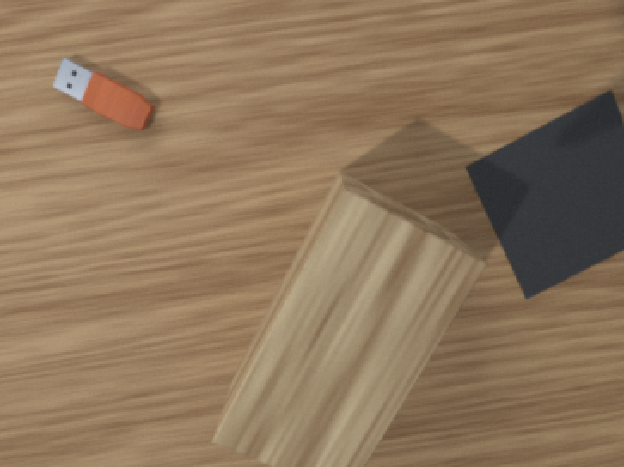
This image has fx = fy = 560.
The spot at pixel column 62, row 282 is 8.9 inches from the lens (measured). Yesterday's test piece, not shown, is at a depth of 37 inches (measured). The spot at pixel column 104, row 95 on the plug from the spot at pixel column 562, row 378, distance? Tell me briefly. Straight line: 8.4 inches.
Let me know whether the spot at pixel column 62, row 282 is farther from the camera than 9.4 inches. No.
